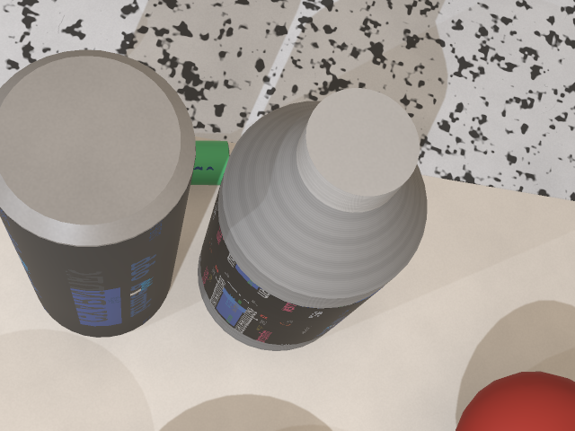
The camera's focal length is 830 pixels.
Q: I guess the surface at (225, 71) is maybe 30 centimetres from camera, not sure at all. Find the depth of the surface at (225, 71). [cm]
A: 36.7 centimetres
